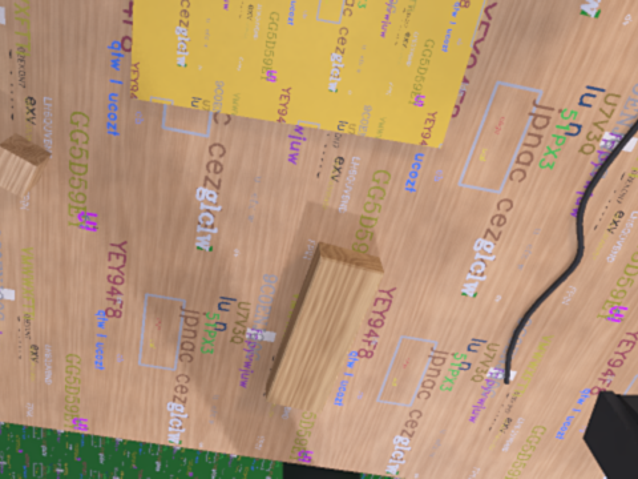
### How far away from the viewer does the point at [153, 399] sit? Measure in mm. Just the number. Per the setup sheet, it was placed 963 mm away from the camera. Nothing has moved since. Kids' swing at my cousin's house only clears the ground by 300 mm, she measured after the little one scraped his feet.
963

